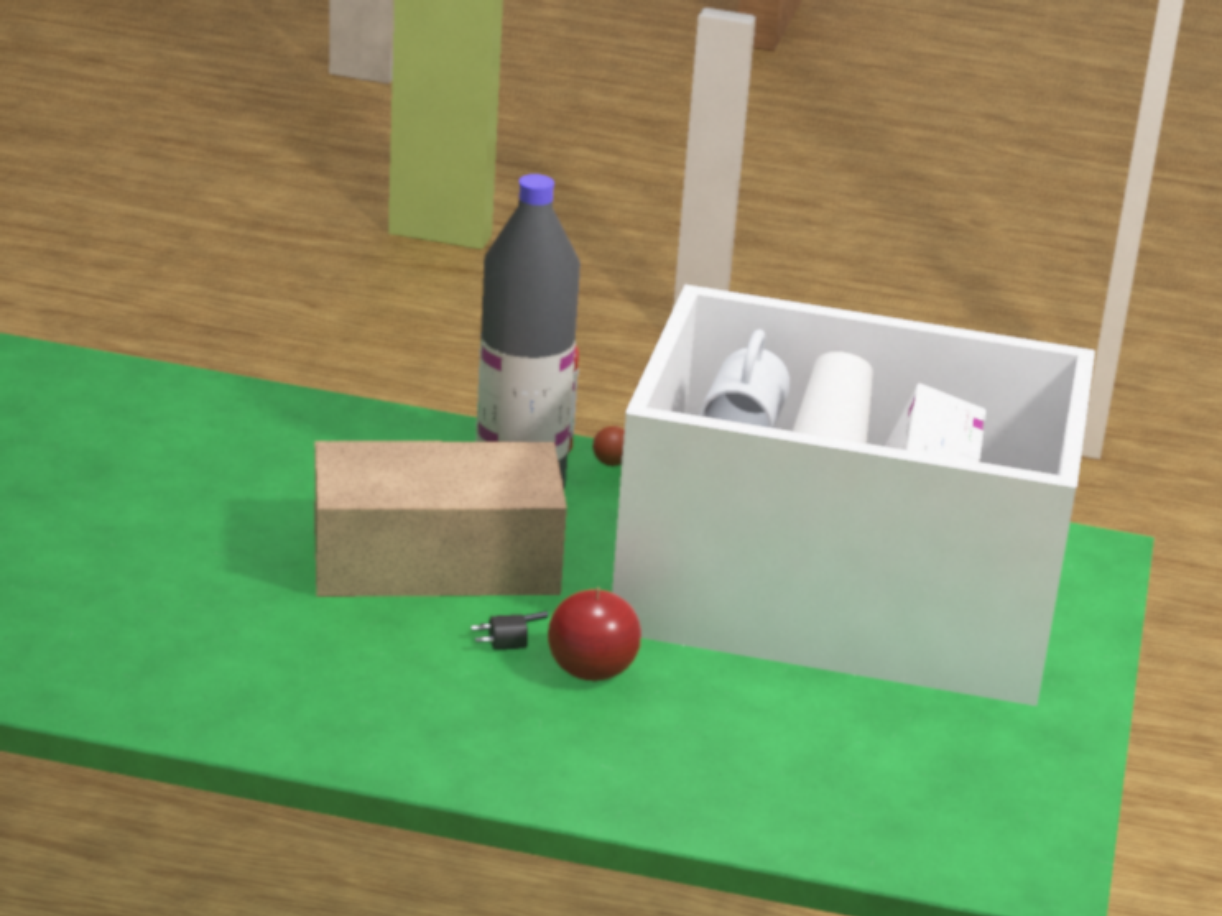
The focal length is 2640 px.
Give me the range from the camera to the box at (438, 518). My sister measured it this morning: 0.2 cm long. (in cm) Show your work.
0.2 cm can't be right, so I'll go by the picture.
Actual size ≈ 21.7 cm
Edges: (314, 518), (564, 518)
Apparent size = 564 - 314 = 250 px
Distance from the camera = focal length × actual size / apparent size = 2640 × 21.7 / 250 = 229.2 cm
